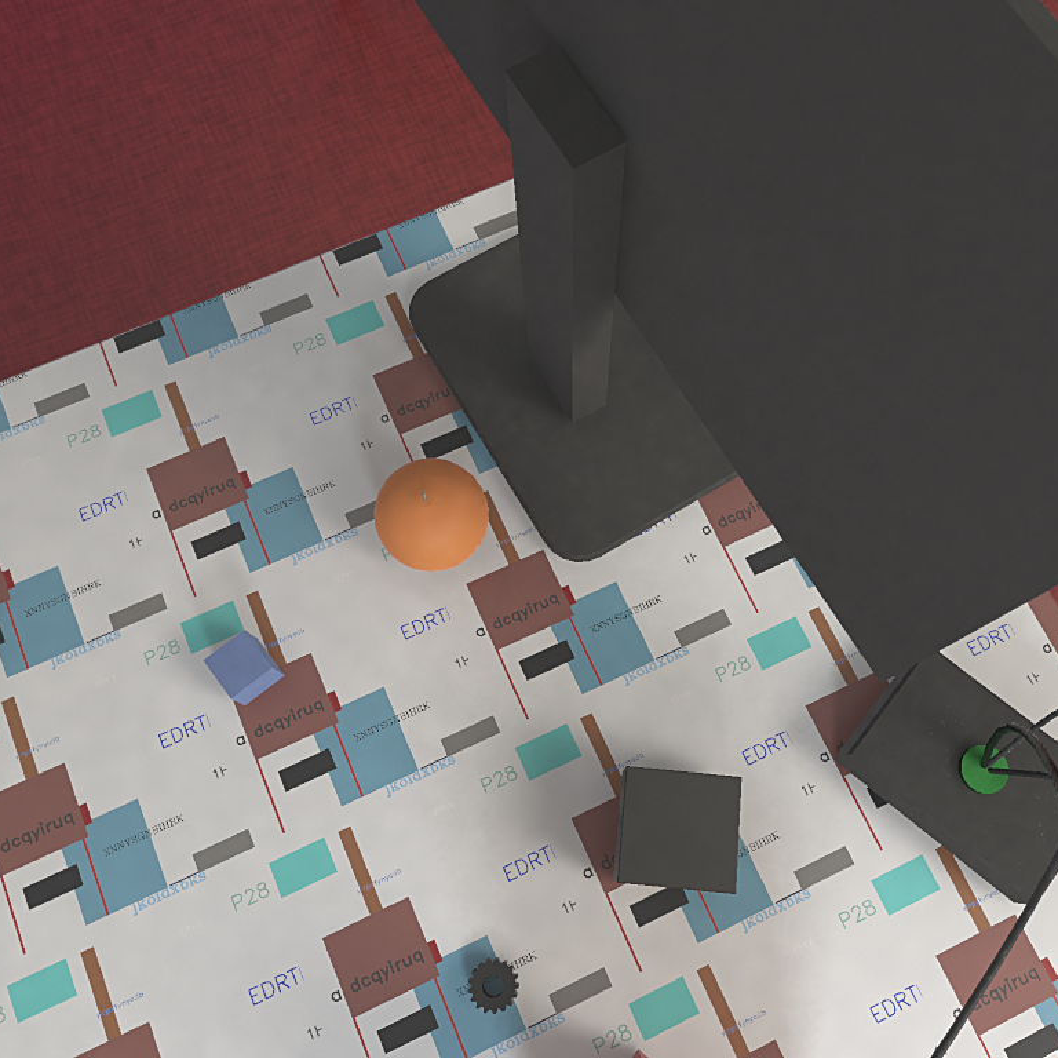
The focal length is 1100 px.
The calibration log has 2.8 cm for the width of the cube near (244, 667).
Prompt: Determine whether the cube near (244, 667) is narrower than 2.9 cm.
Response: yes

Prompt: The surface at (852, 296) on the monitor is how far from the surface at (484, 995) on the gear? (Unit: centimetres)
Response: 39.6 cm

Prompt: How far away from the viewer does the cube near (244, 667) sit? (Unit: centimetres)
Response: 57.4 cm

